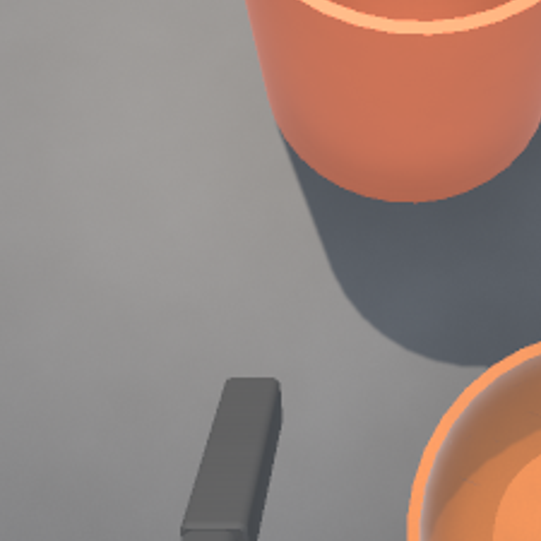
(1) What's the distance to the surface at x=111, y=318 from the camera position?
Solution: Its depth is about 33 cm.
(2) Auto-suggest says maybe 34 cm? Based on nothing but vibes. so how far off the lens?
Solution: Its depth is about 33 cm.
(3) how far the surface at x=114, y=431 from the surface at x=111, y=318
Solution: roughly 3 cm
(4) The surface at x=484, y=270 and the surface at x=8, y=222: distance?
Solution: Estimated: 14 cm.
